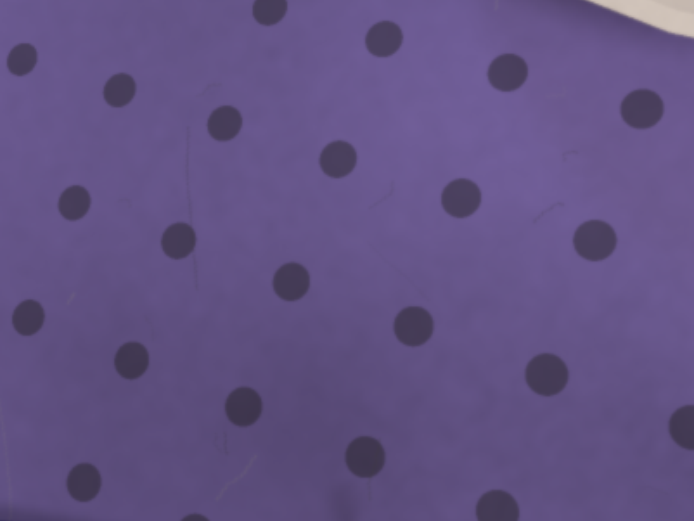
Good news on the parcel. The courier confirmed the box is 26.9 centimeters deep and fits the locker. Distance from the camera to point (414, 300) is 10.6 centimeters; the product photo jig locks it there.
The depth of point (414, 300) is 10.6 centimeters.
